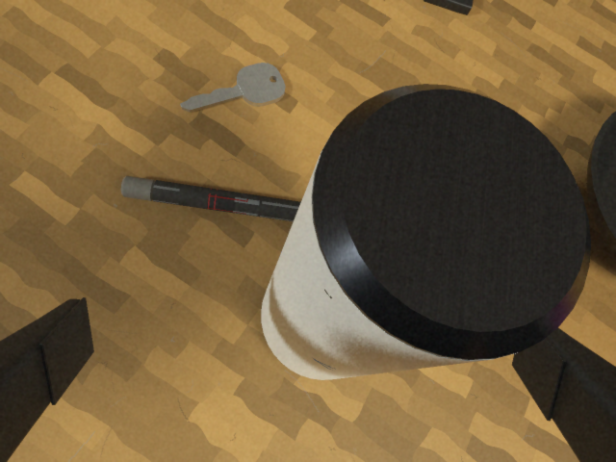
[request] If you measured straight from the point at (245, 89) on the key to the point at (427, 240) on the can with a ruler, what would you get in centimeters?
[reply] 17.9
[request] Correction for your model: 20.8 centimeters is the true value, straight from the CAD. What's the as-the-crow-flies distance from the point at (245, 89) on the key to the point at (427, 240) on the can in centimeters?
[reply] 20.8
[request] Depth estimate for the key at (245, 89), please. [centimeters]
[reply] 27.1
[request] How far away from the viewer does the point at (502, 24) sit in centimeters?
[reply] 32.6
